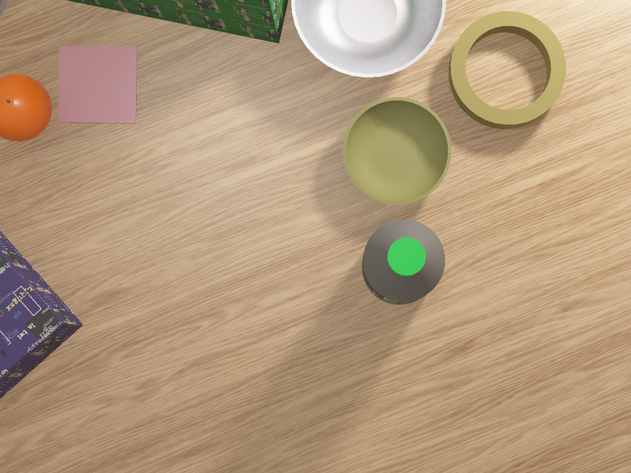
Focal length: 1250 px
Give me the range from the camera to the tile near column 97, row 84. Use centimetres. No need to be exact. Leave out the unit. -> 113
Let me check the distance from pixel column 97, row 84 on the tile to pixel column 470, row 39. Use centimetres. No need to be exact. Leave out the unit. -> 34
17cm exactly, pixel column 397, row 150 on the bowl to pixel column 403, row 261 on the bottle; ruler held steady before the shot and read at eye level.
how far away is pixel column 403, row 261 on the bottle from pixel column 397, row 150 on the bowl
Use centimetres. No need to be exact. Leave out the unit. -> 17
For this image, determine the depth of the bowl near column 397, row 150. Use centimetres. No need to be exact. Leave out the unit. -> 111
